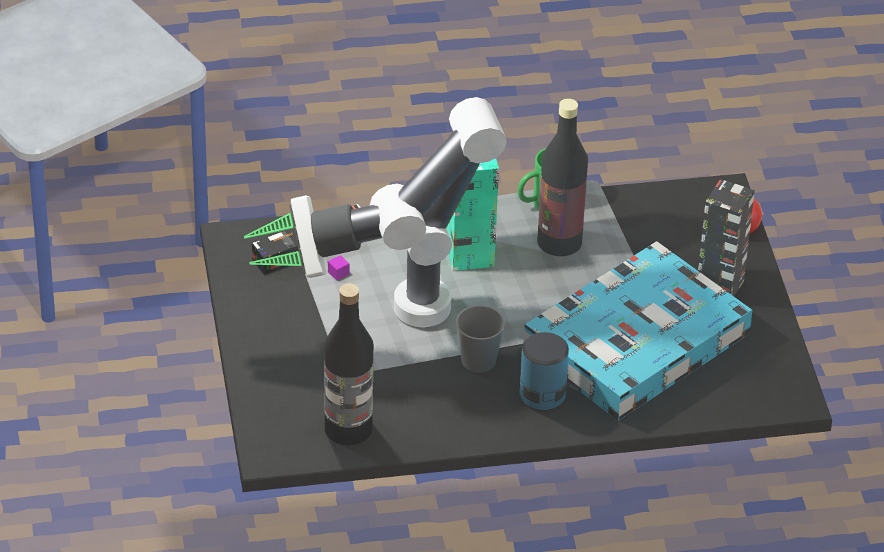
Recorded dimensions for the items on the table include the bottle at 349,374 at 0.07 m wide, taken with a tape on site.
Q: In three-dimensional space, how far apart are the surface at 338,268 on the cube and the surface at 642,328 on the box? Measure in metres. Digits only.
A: 0.49
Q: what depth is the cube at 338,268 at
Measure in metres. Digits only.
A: 5
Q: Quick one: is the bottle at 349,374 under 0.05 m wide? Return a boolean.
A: false
